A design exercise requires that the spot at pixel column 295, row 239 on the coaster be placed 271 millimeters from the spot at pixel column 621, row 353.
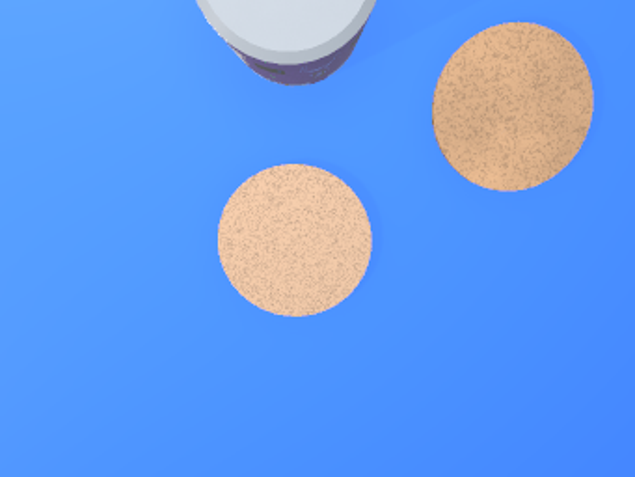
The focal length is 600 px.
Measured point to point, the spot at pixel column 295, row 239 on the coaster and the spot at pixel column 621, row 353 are 220 millimeters apart.
